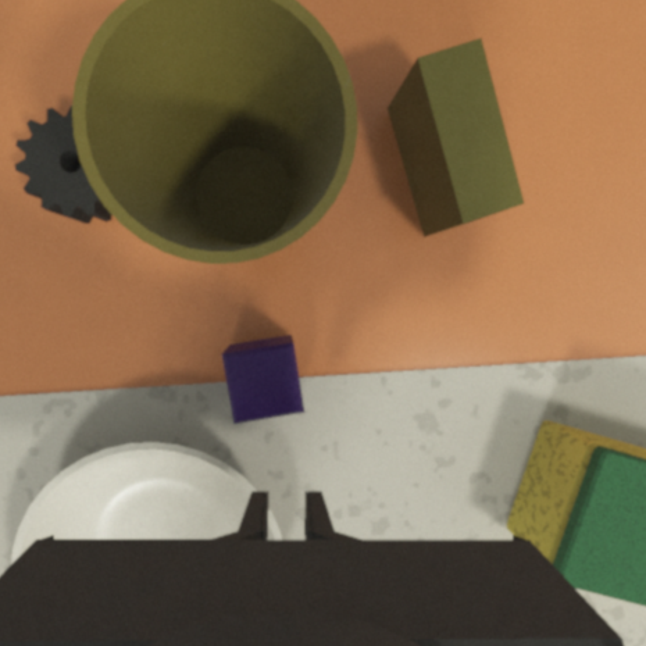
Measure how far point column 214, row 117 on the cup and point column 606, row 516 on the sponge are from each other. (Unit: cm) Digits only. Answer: 21.4
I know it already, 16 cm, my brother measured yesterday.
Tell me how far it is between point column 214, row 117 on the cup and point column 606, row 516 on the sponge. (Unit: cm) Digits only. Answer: 16
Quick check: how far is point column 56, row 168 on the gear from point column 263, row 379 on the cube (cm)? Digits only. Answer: 8.7
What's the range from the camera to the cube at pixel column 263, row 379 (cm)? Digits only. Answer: 10.9
